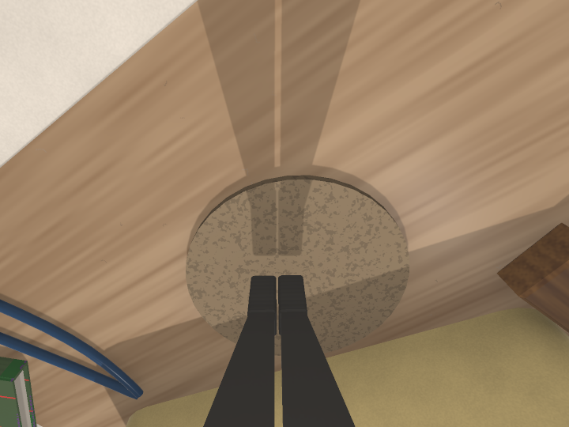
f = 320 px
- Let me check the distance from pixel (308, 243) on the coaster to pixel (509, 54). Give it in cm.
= 8.7
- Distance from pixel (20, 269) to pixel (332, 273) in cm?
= 12.7
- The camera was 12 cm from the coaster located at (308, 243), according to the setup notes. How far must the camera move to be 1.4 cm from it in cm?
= 10.6
